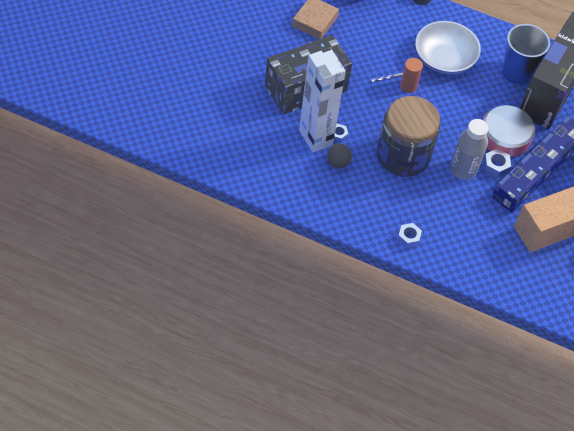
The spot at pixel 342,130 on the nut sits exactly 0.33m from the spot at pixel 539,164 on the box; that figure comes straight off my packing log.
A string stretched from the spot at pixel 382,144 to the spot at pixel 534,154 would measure 0.26m.
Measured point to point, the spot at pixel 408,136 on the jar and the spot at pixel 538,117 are 0.29m apart.
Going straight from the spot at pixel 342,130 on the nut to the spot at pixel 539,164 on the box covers 0.33m.
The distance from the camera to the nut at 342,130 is 1.88m.
